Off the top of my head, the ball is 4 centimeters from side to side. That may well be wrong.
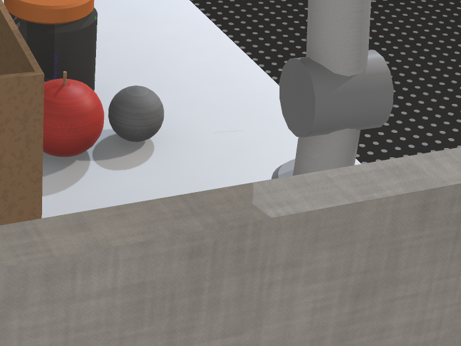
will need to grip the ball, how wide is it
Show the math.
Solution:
Depth ~ 93.1 cm
Opposite edges: (108, 113), (164, 113)
Span in pixels = 164 - 108 = 56 px
Focal length ~ 1240 px
Real span = depth * span in pixels / focal length = 93.1 * 56 / 1240 = 4.2 cm
